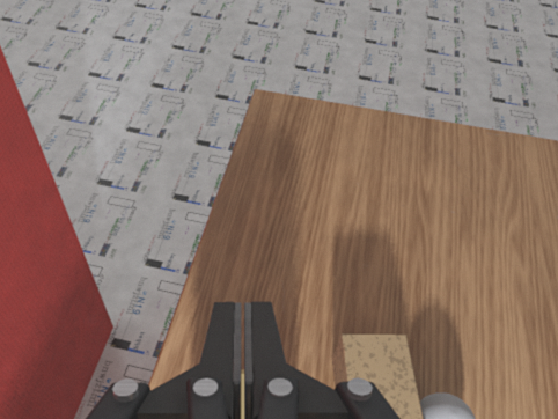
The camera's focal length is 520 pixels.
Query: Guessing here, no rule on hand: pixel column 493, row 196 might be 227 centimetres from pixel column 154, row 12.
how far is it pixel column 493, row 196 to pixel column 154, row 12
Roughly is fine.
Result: approx. 199 centimetres
